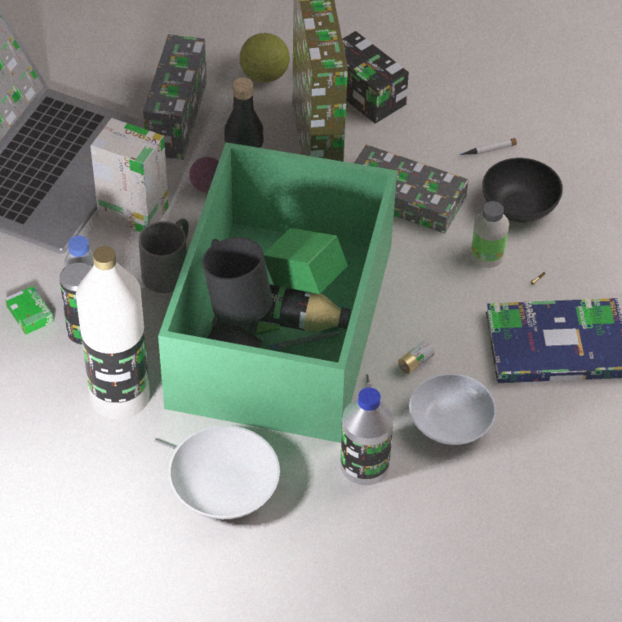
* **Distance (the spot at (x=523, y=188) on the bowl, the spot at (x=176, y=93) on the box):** 0.57 m
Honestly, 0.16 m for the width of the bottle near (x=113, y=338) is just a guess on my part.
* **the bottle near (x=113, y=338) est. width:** 0.09 m
